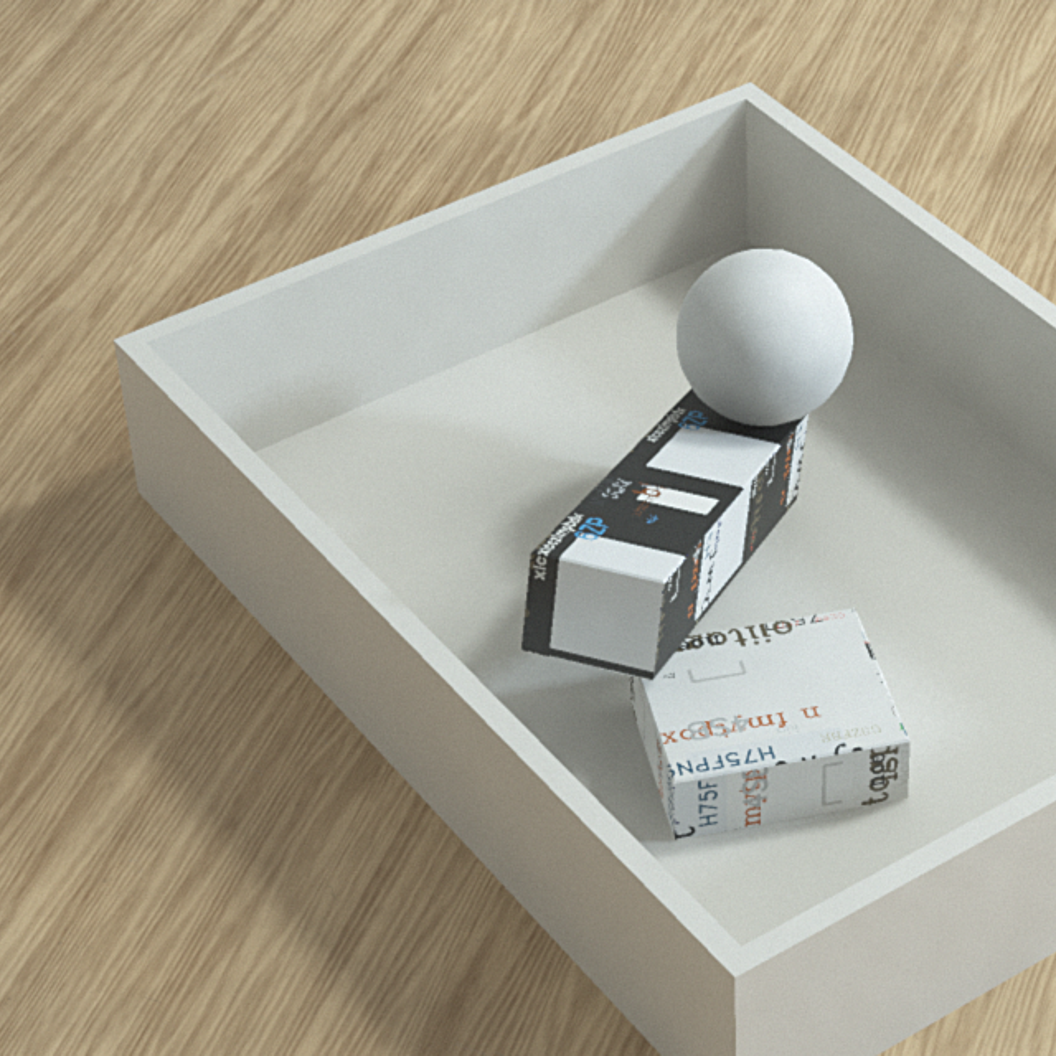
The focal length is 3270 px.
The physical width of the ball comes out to 2.6 inches.
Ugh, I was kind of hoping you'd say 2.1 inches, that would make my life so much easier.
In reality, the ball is 2.6 inches wide.
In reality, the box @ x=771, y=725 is 3.5 inches wide.
